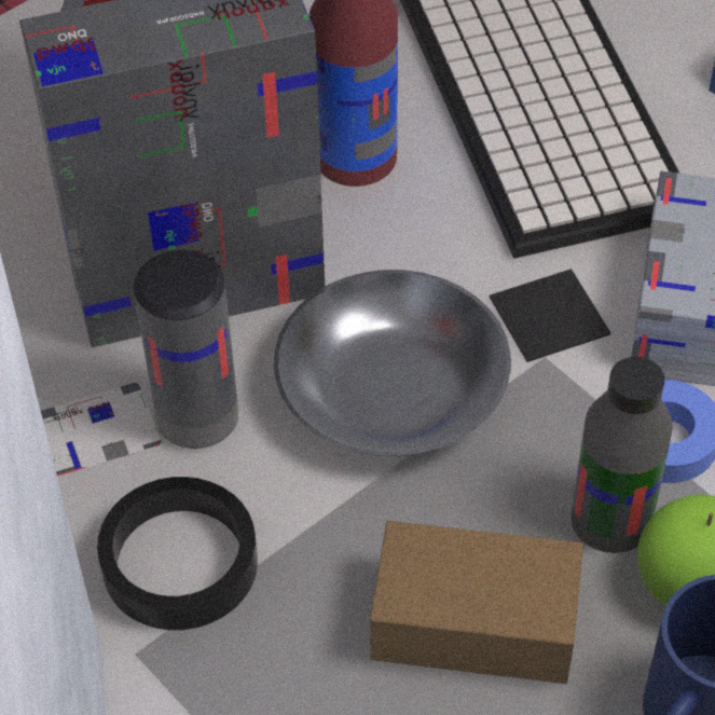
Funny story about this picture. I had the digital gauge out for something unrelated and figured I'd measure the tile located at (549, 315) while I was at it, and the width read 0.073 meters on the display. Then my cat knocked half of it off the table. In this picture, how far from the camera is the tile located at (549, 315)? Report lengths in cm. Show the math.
Physical span ~ 7.3 cm, as given
Opposite edges: (508, 328), (591, 301)
Span in the image = sqrt((591 - 508)**2 + (328 - 301)**2) = 87 px
Focal length ~ 1870 px
Distance = focal length * physical span / span in the image = 1870 * 7.3 / 87 = 156.9 cm
